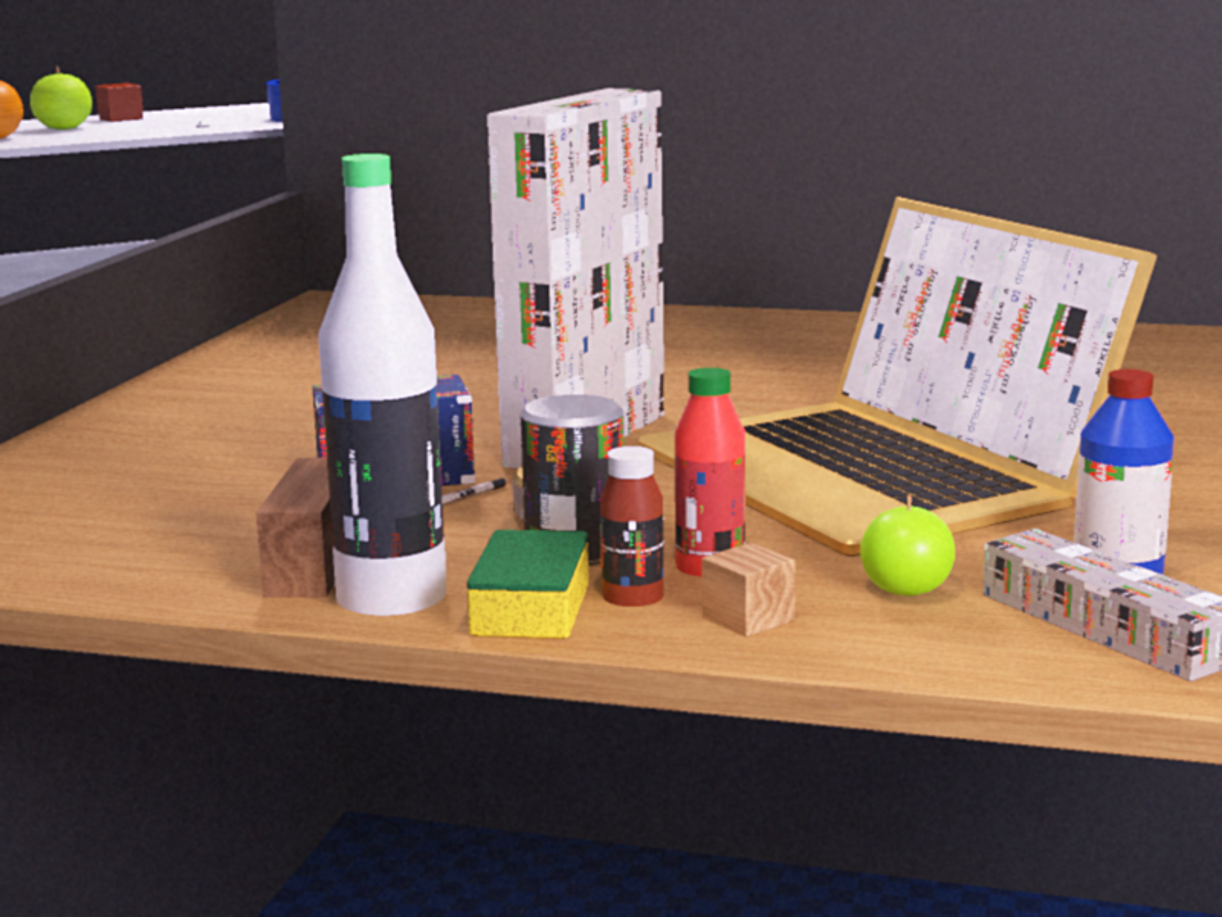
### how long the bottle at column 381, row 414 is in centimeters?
30.5 cm

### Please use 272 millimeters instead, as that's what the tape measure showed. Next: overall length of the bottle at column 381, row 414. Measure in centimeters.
27.2 cm

